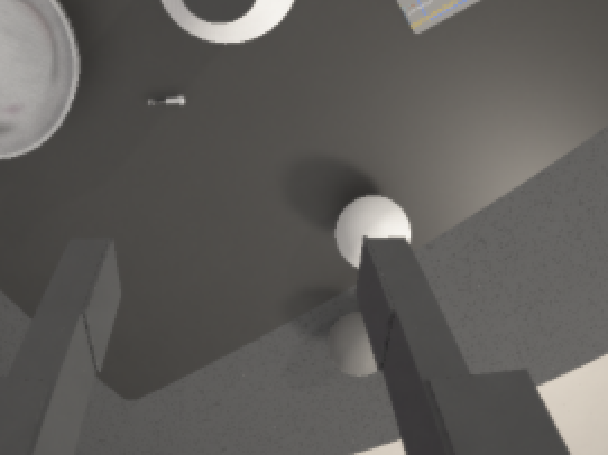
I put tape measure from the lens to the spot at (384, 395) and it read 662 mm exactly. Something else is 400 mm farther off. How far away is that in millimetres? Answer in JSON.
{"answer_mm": 1062}
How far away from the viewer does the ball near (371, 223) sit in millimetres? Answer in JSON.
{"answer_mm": 465}
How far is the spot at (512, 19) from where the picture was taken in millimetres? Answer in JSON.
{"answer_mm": 439}
